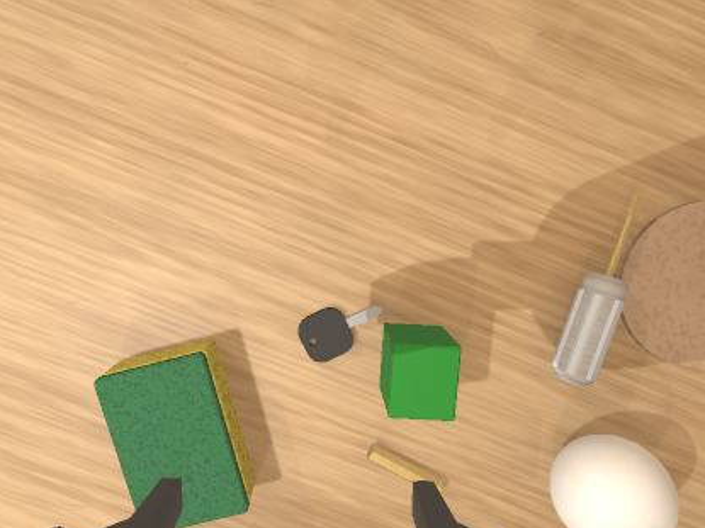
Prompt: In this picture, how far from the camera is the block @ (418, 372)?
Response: Roughly 9 inches.

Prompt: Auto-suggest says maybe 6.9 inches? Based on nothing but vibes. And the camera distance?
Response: Roughly 9 inches.

